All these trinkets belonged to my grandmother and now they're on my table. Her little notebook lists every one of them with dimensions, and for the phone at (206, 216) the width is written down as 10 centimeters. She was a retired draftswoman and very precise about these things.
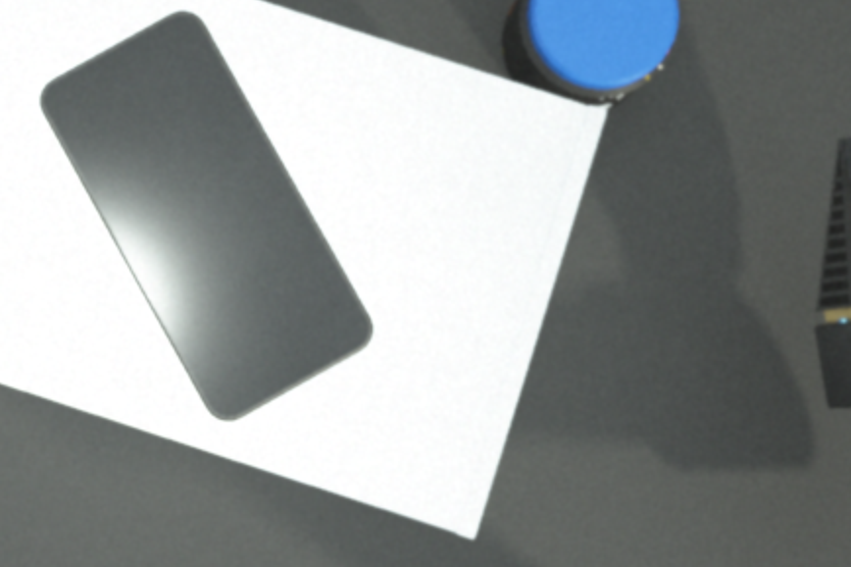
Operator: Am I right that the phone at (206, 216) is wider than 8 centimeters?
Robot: yes
